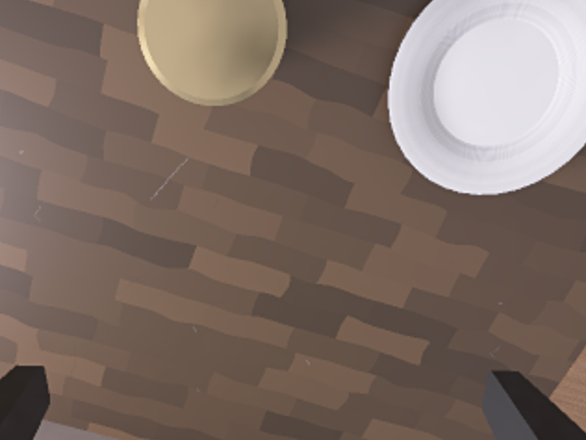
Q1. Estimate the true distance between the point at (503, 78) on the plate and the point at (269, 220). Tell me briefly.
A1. That's roughly 19 centimeters.

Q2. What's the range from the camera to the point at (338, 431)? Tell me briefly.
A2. It's about 52.2 centimeters away.

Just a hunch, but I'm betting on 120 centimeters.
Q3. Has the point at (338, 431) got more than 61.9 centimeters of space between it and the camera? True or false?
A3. False

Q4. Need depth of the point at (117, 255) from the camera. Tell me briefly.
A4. 44.7 centimeters or so.

